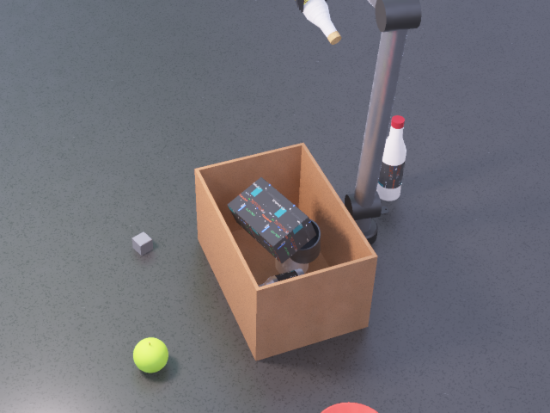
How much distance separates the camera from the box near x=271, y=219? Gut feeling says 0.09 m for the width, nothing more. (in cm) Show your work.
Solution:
Physical size ~ 10.9 cm
Edge pixels: (254, 238), (289, 200)
Size in pixels = sqrt((289 - 254)**2 + (238 - 200)**2) = 52 px
Focal length ~ 960 px
Distance = focal length * physical size / size in pixels = 960 * 10.9 / 52 = 201.2 cm
